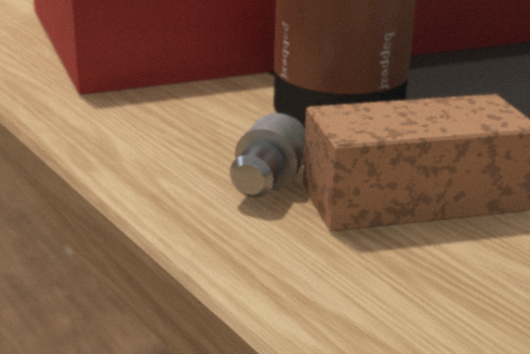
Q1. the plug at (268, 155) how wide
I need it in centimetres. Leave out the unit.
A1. 2

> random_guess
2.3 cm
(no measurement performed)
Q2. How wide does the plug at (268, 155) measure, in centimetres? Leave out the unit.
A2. 2

